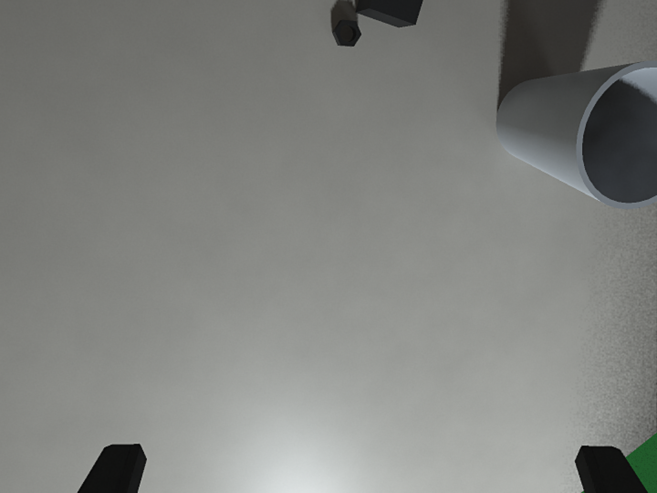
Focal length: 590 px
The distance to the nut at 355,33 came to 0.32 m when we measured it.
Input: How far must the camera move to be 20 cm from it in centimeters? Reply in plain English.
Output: That would be 12 cm.
